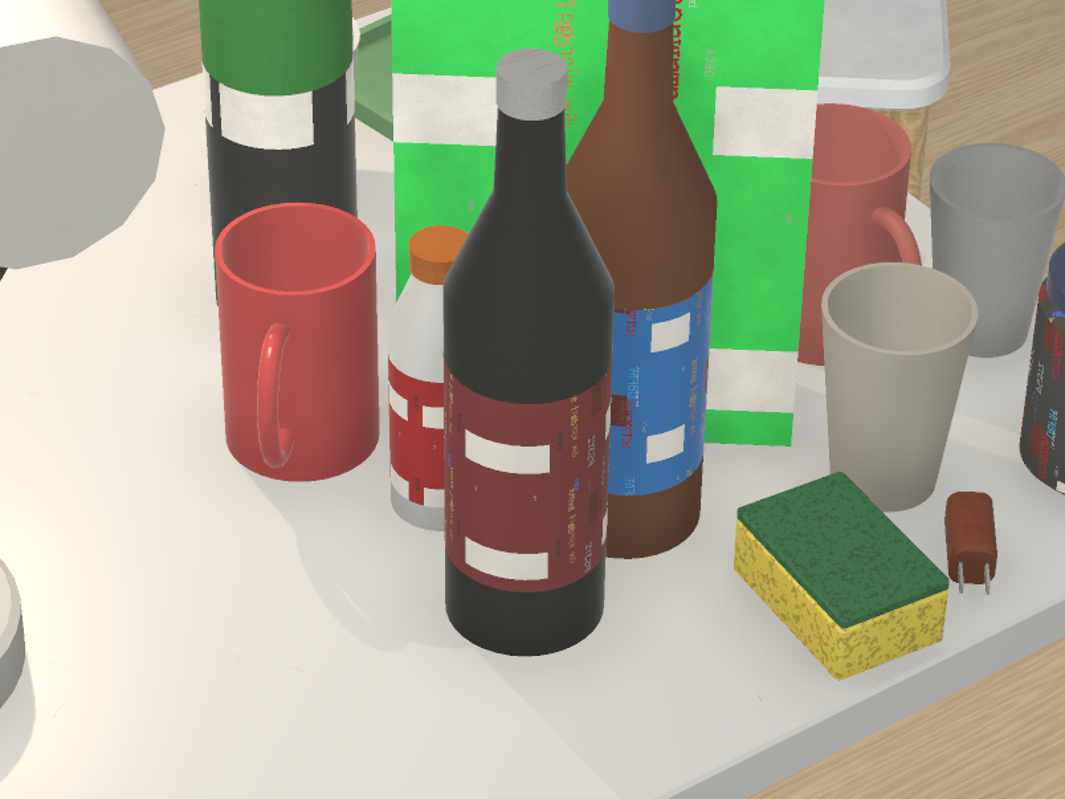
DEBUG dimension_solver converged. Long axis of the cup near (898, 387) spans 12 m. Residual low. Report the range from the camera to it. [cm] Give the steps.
12 m can't be right, so I'll go by the picture.
Physical size ~ 12.3 cm
Endpoints: (899, 263), (899, 510)
Size in the image = 510 - 263 = 247 px
Focal length ~ 3430 px
Distance from the camera = focal length * physical size / size in the image = 3430 * 12.3 / 247 = 170.8 cm
